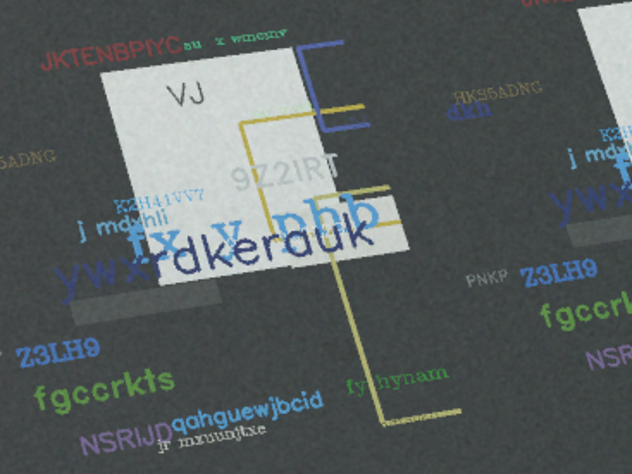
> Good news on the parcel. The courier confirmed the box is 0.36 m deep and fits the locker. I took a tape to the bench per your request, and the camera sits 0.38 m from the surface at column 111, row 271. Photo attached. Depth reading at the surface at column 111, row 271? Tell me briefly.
It's 0.38 m.
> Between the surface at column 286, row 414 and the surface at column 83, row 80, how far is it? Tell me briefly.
0.051 m
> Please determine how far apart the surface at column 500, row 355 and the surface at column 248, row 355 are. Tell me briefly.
0.032 m
